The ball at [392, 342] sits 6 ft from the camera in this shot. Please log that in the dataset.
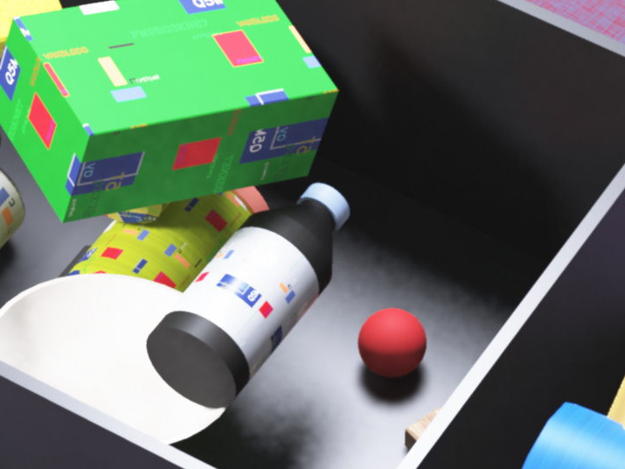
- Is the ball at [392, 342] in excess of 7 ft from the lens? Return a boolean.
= false
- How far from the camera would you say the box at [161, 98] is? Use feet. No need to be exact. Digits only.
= 6
